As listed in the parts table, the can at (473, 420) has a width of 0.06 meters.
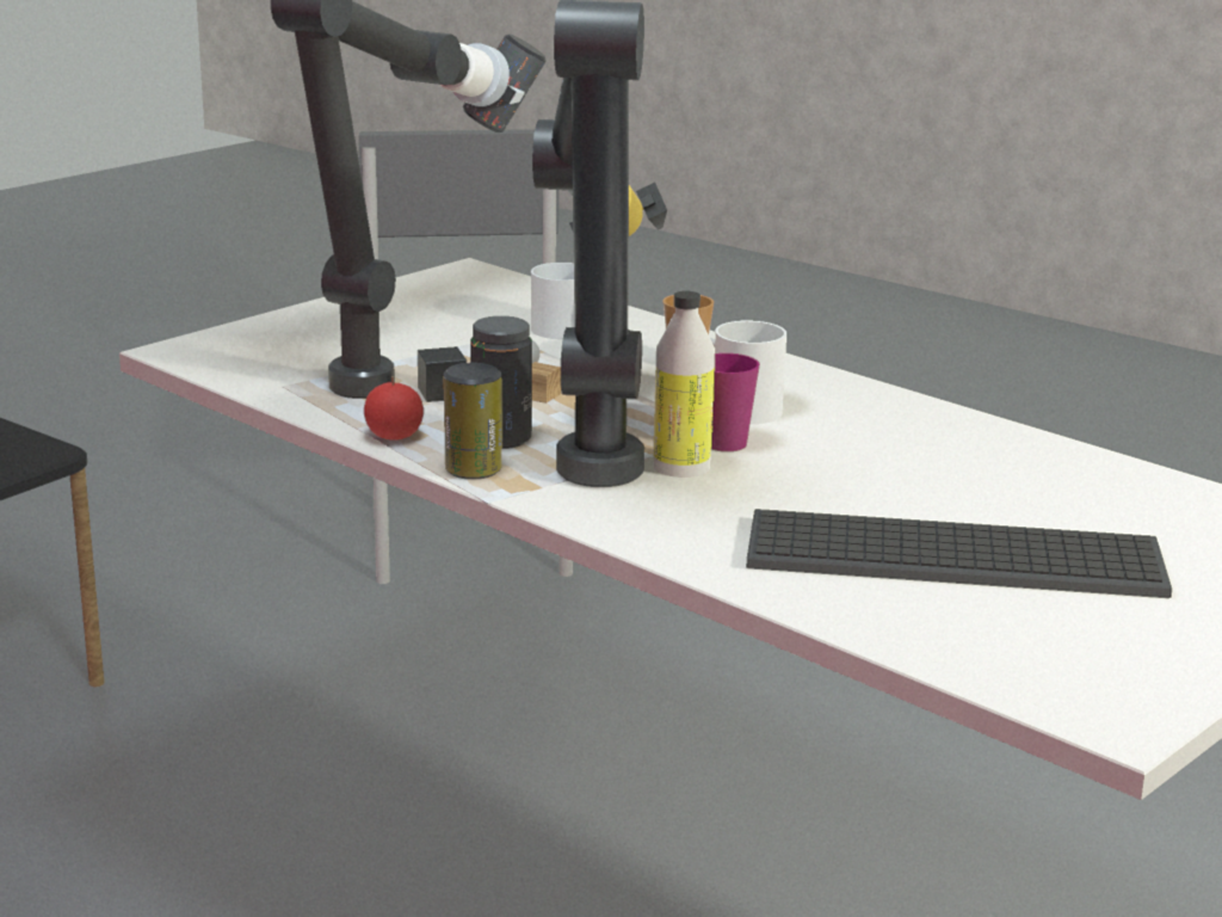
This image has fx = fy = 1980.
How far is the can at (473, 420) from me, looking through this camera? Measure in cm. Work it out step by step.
True span = 6.0 cm (your figure)
Opposite edges: (444, 421), (500, 421)
Apparent span = 500 - 444 = 56 px
Depth = focal length * true span / apparent span = 1980 * 6.0 / 56 = 212.1 cm
